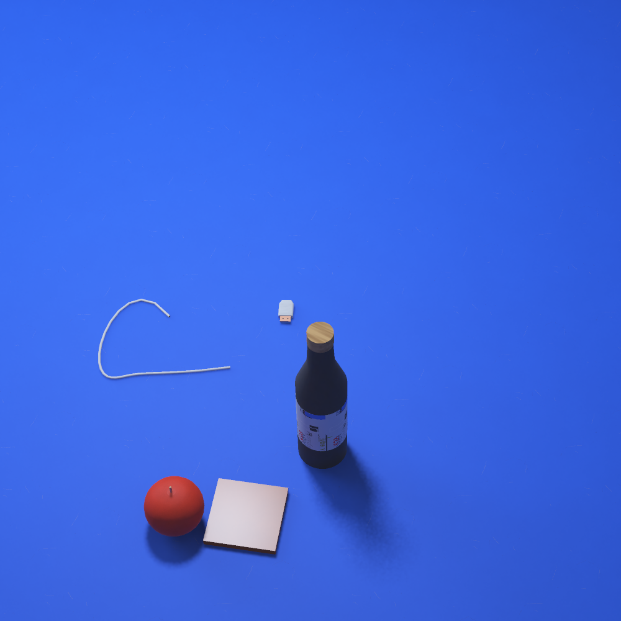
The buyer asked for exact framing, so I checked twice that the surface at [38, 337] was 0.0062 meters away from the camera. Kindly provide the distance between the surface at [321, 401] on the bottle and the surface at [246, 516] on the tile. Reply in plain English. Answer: Around 0.18 meters.
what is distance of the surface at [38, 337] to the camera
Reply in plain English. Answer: Roughly 1.7 meters. The 0.0062 meters figure must have the wrong number or unit.
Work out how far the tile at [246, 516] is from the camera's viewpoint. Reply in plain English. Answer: The camera is 1.51 meters from the tile at [246, 516].
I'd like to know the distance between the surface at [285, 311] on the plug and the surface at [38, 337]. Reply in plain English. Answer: Looks like 0.33 meters.
